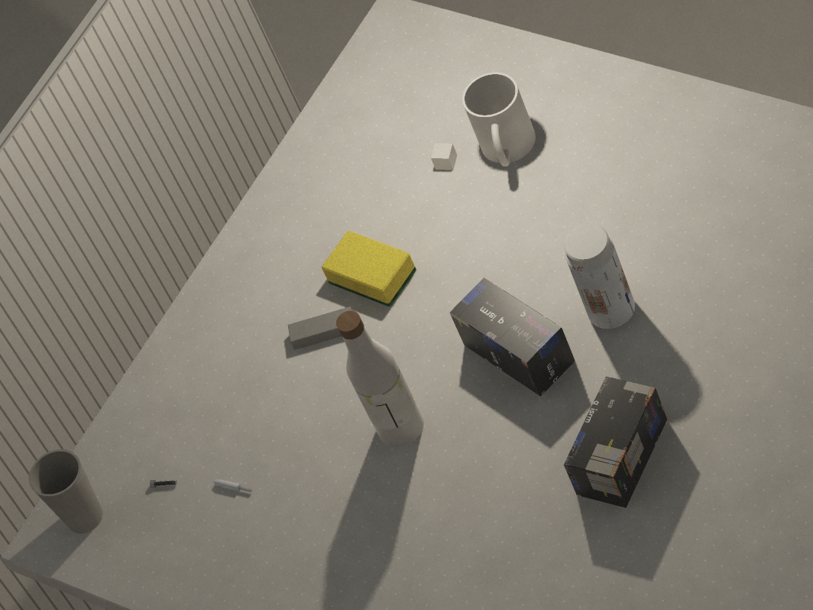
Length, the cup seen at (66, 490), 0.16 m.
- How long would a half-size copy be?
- That comes to 0.08 m.
